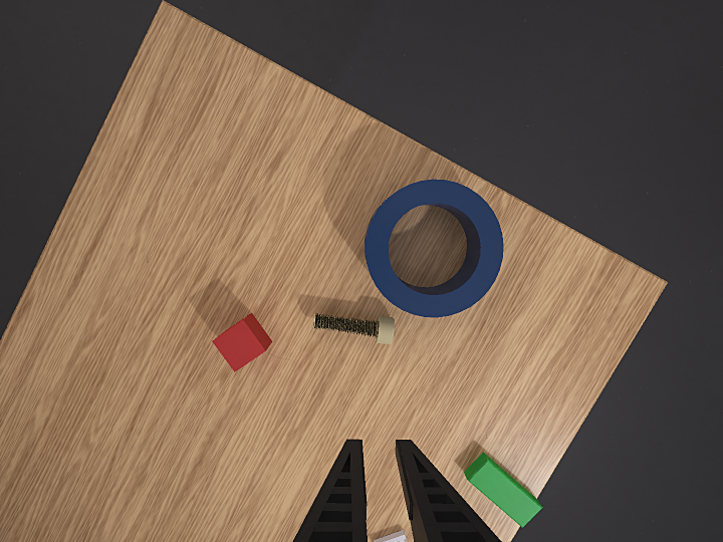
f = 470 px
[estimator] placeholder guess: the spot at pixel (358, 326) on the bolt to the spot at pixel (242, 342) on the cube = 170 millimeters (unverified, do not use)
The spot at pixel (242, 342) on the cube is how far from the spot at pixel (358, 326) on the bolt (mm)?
Approximately 103 millimeters

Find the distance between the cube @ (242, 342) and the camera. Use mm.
Approximately 407 millimeters

